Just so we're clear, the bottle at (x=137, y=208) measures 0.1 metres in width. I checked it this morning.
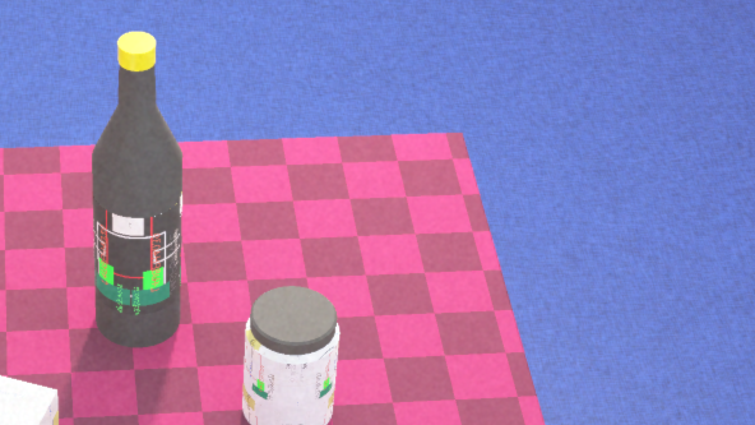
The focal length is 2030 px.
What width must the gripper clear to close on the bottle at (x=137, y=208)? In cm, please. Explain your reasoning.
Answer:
Physical size ≈ 10.0 cm, as given
There's nothing to calculate: the width is 10.0 cm.
